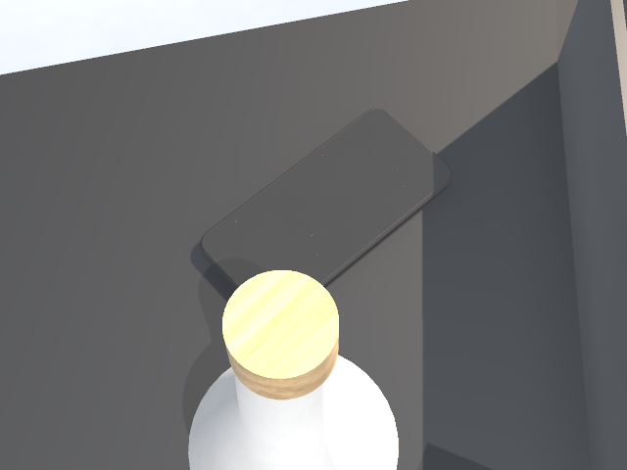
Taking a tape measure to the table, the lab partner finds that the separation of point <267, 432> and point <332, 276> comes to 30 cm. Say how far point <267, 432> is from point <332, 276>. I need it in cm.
The stated value is 30 cm.

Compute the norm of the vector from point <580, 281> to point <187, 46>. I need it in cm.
31.1 cm

